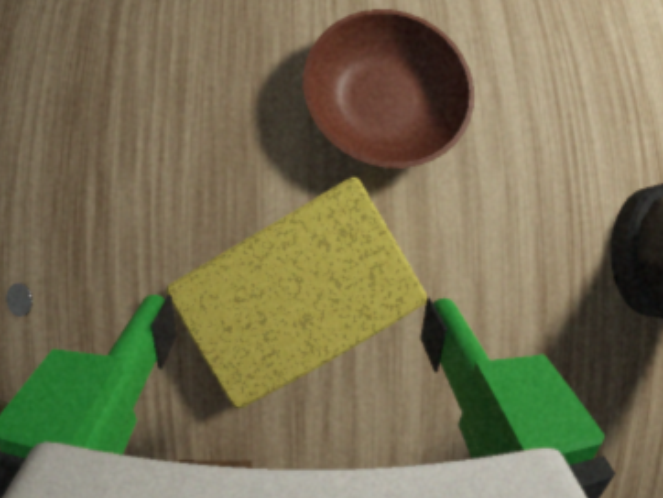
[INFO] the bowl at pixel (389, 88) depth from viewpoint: 9.4 in.
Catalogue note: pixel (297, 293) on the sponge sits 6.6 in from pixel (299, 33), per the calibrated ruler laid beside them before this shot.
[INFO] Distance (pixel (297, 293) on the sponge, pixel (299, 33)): 6.6 in.
